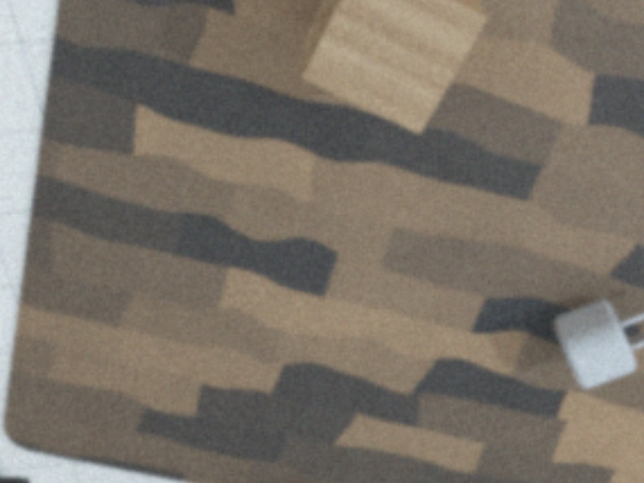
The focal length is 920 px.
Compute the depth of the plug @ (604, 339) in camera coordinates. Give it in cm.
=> 35.1 centimeters
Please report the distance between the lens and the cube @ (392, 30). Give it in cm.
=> 27.8 centimeters
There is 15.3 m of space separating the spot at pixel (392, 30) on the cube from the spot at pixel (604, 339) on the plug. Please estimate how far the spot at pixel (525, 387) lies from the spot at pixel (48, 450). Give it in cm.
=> 21.5 centimeters
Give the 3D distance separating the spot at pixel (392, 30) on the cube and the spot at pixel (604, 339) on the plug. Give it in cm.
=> That 15.3 m doesn't fit this picture. I'd estimate 15.3 centimeters.
